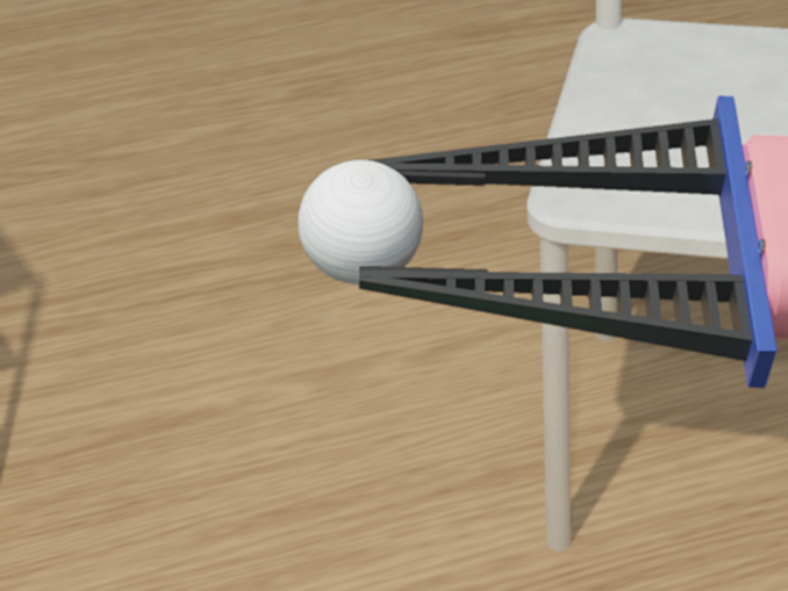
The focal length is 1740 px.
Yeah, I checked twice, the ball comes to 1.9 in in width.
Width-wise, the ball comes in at 1.9 in.
